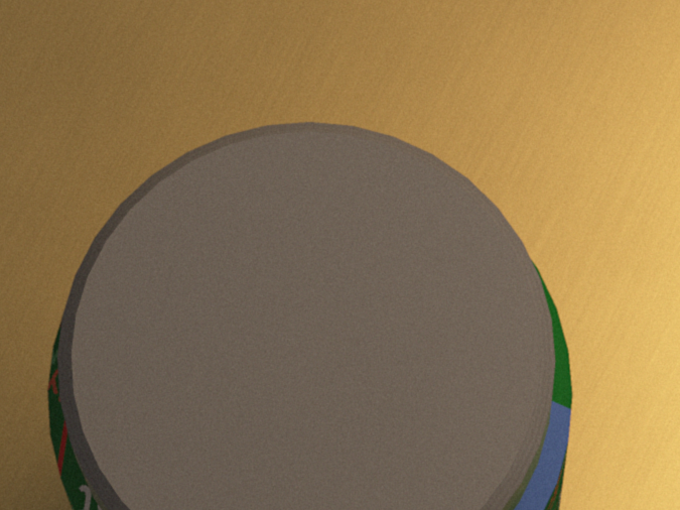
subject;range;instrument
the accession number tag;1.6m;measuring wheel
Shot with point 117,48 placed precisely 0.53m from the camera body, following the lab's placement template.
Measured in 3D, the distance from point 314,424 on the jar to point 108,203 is 0.116m.
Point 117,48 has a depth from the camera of 0.53m.
